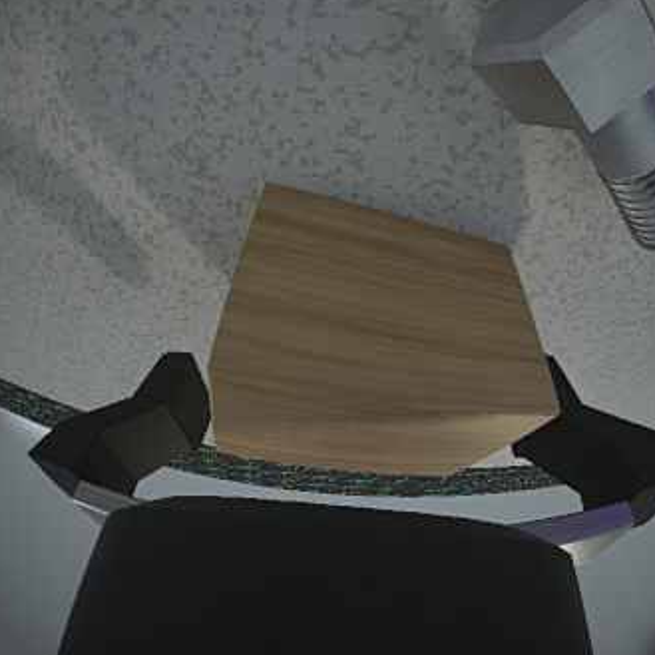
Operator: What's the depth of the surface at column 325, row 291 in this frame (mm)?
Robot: 61 mm
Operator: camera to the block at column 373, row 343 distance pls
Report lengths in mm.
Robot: 57 mm
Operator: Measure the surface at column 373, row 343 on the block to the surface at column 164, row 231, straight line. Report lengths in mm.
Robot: 61 mm
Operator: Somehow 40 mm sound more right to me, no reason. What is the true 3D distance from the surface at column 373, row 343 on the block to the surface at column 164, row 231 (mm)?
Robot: 61 mm
